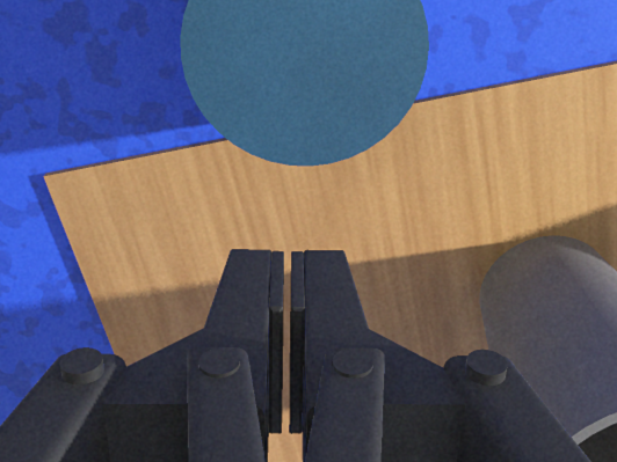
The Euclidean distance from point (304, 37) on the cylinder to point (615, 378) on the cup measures 11 cm.
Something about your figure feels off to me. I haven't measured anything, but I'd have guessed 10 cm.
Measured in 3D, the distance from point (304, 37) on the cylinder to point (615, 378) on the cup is 11 cm.
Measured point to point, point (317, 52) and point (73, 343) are 15 cm apart.
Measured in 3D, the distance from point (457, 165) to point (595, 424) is 10 cm.
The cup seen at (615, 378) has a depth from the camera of 19 cm.
